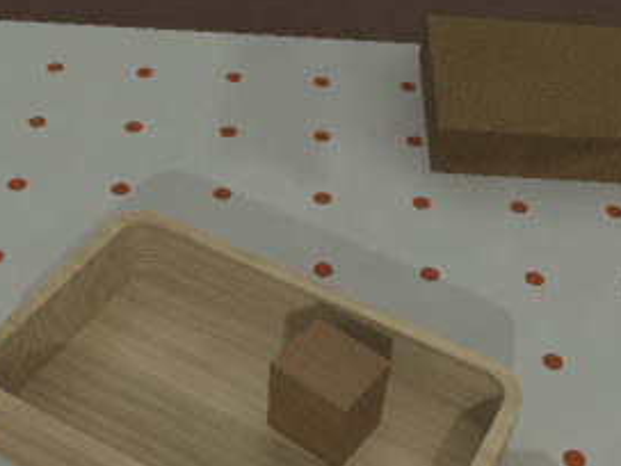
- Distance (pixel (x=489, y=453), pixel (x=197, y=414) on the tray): 11 cm.
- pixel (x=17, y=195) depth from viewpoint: 43 cm.
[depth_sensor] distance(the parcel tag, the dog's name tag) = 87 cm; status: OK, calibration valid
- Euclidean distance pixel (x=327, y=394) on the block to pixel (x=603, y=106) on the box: 23 cm.
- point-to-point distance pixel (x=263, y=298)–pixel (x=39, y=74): 20 cm.
